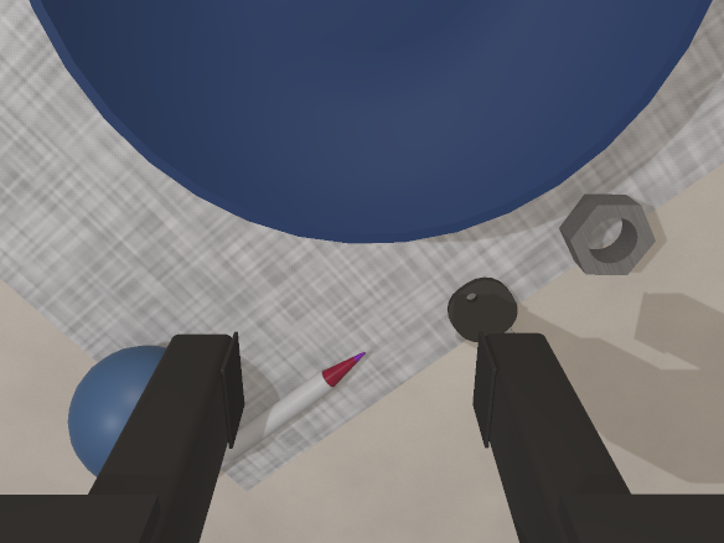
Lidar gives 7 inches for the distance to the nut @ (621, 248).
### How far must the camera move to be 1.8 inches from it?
5.2 inches.

